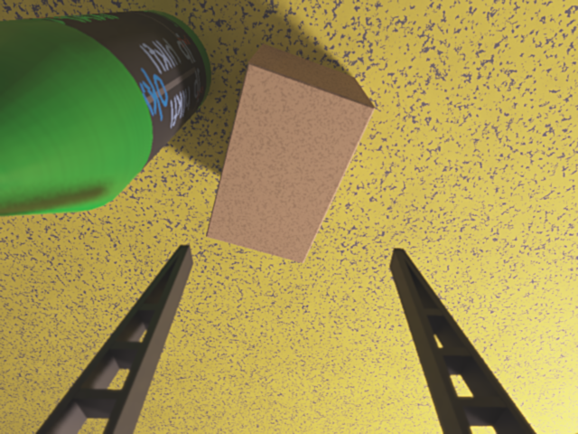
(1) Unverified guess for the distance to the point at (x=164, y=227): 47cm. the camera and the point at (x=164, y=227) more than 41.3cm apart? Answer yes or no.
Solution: no
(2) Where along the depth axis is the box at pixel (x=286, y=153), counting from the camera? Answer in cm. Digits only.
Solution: 17.6
